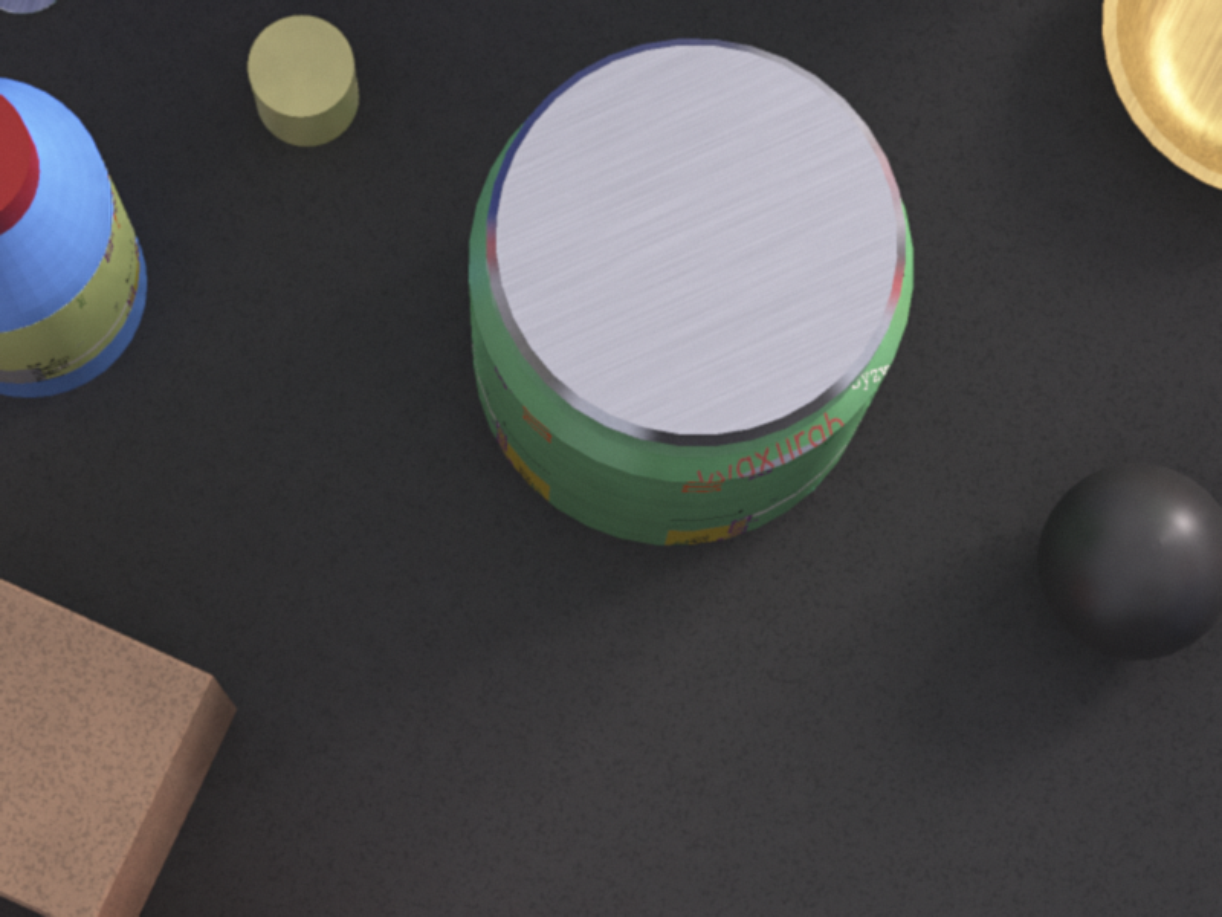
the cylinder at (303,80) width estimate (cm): 2.3
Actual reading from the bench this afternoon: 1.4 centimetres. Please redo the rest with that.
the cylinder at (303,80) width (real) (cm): 1.4
